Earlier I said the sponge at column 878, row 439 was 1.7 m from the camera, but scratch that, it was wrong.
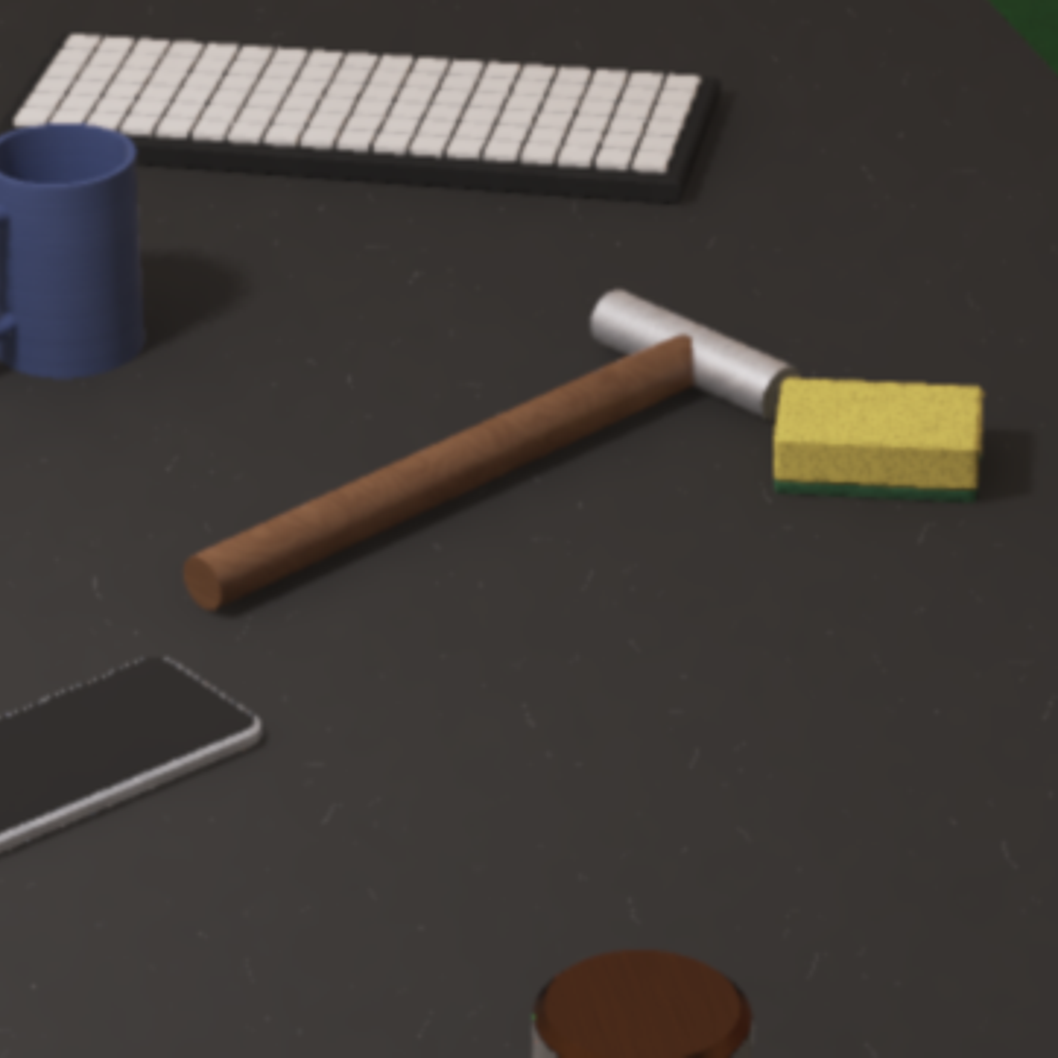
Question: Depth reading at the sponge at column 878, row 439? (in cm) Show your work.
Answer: Physical size ≈ 9.0 cm
Endpoints: (775, 435), (980, 445)
Apparent size = √((980 - 775)² + (445 - 435)²) = 205 px
Focal length ≈ 4960 px
Depth = focal length × physical size / apparent size = 4960 × 9.0 / 205 = 217.8 cm
